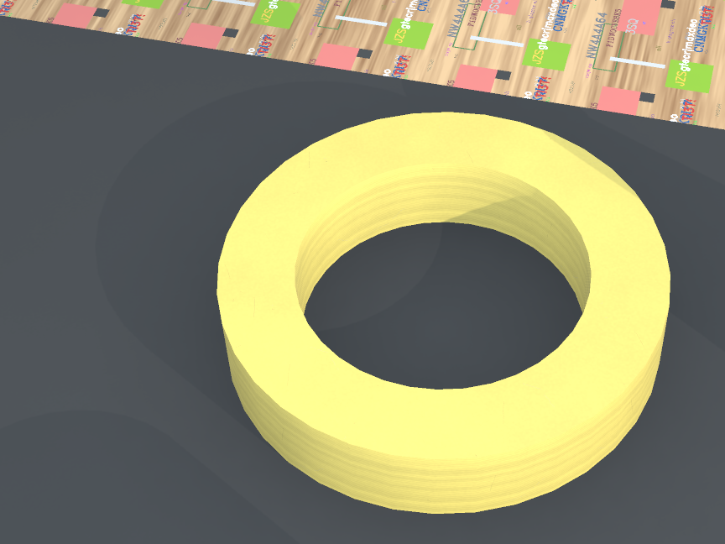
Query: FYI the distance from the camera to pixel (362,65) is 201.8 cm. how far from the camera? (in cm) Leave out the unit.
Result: 201.8
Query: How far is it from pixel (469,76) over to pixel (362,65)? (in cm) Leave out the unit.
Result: 14.2
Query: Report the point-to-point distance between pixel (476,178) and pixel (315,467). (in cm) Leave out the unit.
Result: 11.7
